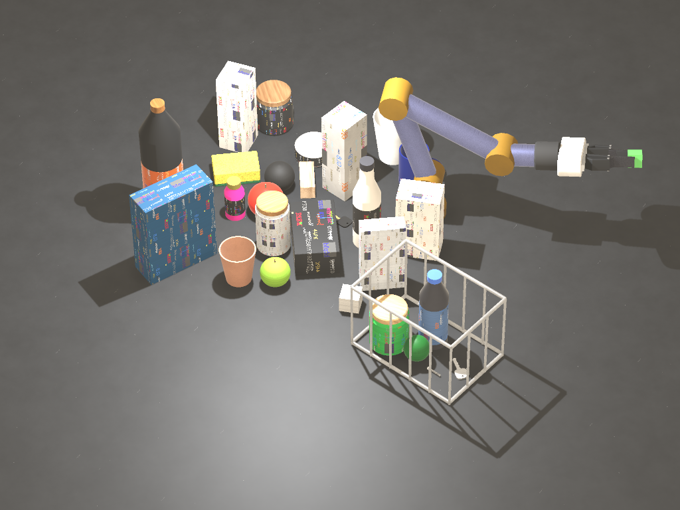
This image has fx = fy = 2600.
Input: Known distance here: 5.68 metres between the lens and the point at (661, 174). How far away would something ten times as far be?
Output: 56.8 metres
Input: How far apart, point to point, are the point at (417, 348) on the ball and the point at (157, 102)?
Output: 0.75 metres
